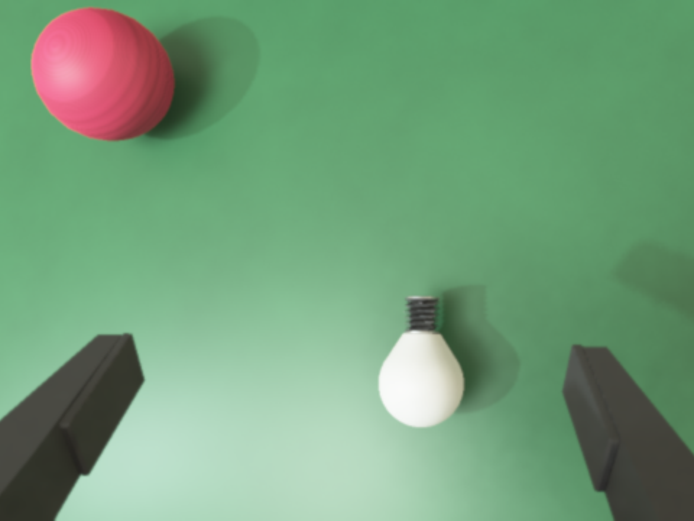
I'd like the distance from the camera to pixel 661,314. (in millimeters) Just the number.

202

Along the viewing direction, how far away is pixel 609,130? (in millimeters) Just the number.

218

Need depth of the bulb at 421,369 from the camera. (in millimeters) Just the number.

198

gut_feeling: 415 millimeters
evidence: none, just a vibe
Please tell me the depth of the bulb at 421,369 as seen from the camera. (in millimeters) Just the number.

198

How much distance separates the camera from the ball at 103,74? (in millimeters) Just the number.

239

